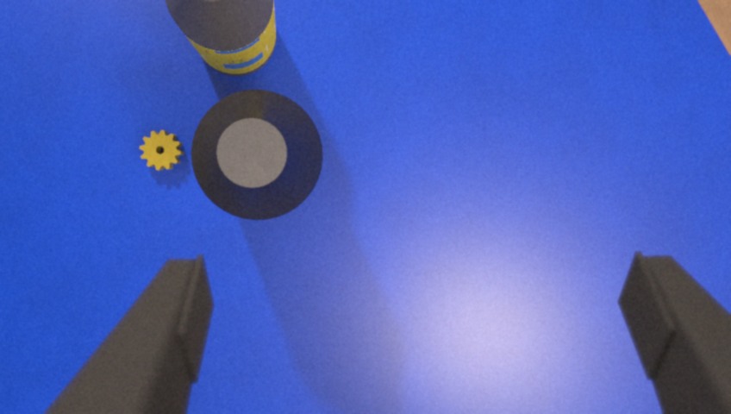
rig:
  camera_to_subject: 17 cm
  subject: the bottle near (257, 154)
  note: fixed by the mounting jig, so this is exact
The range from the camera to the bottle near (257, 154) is 17 cm.
